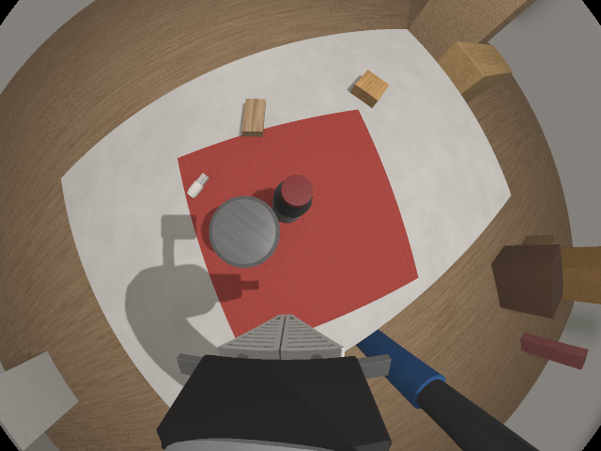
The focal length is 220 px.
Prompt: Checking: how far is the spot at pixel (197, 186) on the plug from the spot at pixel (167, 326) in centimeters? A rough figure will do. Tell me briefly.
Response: Approximately 22cm.

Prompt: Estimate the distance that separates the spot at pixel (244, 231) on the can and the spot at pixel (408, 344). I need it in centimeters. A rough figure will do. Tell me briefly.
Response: Estimated: 155cm.

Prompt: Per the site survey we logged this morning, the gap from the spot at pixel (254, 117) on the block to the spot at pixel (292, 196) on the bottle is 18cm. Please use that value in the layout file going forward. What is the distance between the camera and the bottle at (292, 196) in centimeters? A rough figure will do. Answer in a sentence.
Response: It's 21cm away.

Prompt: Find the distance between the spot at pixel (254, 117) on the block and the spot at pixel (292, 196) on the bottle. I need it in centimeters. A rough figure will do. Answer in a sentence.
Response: I'll go with the given 18cm.

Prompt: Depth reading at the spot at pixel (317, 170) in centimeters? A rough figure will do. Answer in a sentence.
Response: That's 33cm.

